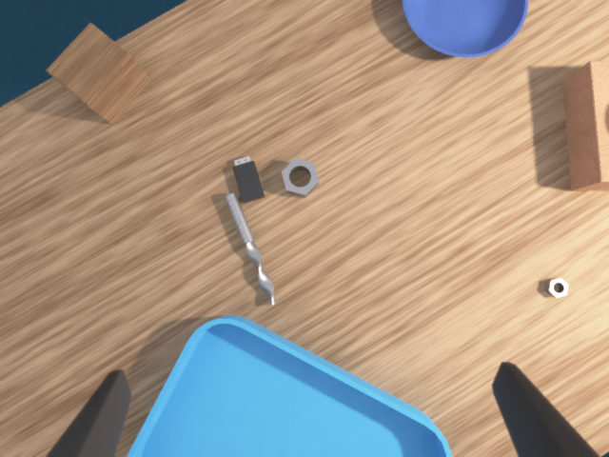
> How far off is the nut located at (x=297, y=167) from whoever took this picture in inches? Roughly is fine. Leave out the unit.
16
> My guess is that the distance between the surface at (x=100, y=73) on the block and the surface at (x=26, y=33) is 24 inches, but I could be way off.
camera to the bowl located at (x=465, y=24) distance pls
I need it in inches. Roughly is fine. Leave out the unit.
16
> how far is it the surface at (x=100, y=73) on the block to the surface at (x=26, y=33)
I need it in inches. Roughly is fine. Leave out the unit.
57
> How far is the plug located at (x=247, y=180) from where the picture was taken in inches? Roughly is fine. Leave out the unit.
16
